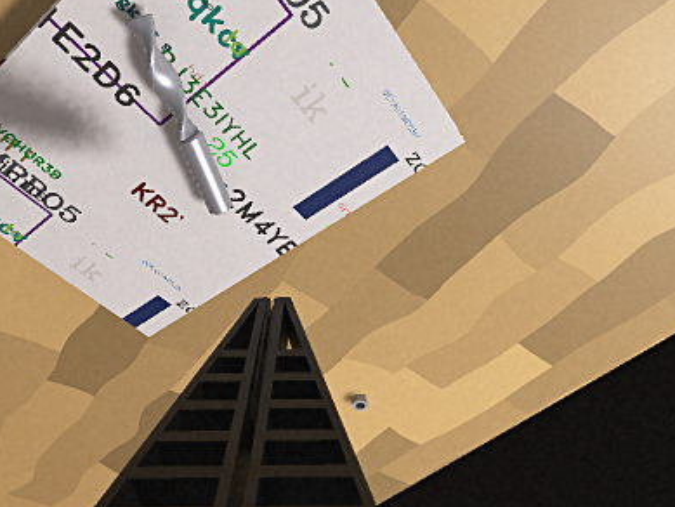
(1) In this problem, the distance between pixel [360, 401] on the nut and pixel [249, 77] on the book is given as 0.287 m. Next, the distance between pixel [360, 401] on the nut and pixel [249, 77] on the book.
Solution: 0.287 m.
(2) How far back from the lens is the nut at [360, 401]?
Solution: 0.409 m.
